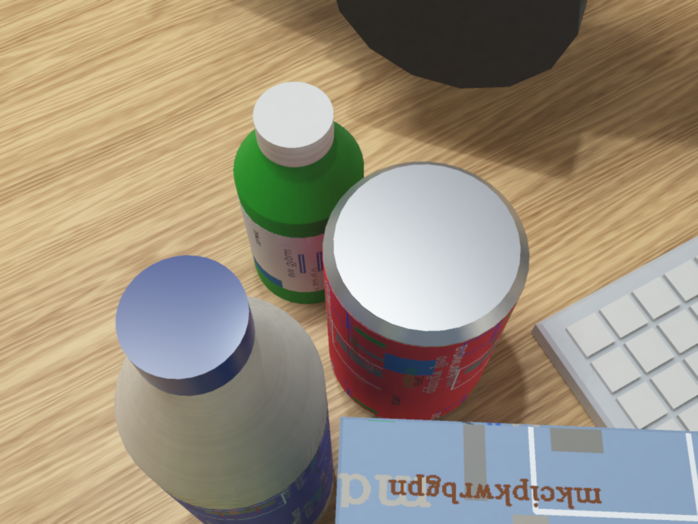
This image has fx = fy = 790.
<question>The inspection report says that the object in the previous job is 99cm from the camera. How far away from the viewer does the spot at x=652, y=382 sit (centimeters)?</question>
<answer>About 35.5 centimeters</answer>
